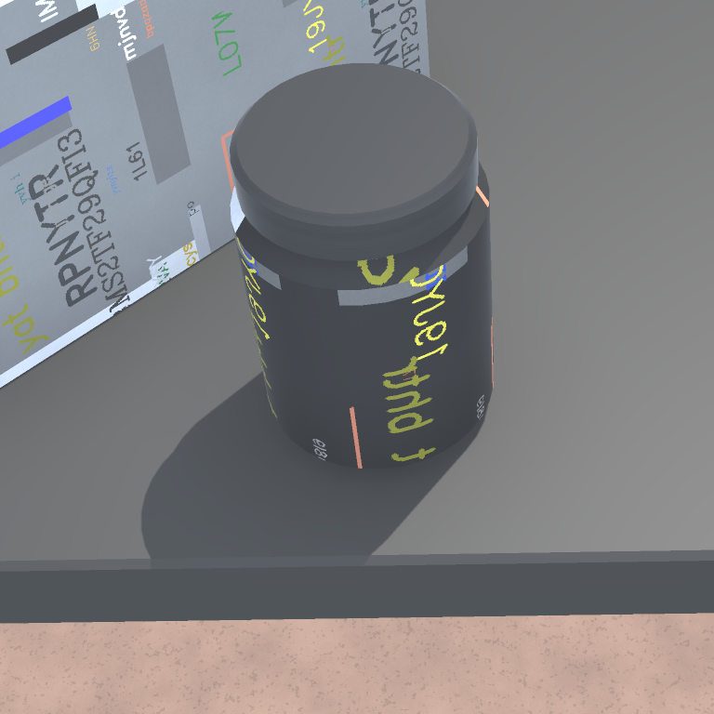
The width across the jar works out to 62 mm.
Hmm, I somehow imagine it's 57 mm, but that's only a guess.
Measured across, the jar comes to 62 mm.
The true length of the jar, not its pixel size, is 106 mm.
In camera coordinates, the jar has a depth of 339 mm.
